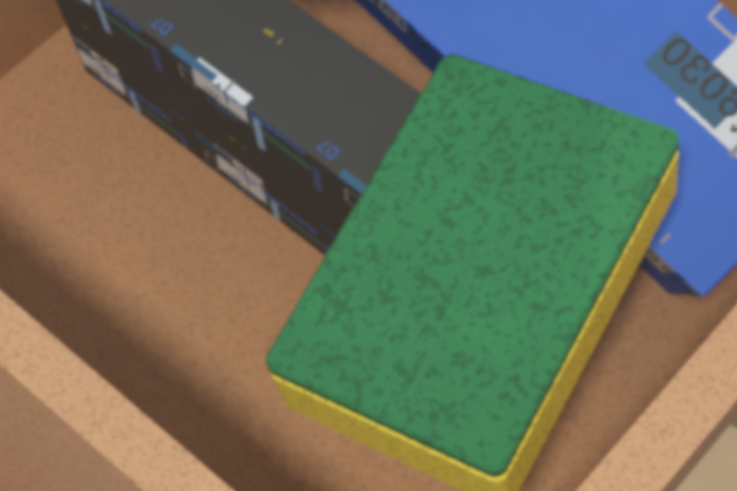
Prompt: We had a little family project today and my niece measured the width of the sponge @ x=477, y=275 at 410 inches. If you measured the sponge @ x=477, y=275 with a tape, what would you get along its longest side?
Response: 4.4 inches

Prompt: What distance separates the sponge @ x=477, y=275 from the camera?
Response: 17.1 inches

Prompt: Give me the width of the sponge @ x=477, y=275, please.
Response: It looks closer to 3 inches, so I'd double-check that 410 inches.

